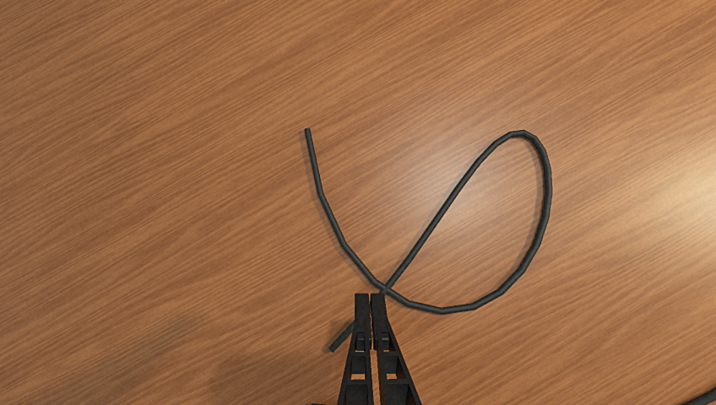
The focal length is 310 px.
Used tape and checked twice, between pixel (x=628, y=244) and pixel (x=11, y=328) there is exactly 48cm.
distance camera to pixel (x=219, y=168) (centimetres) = 26
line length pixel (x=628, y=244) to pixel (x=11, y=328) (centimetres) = 48
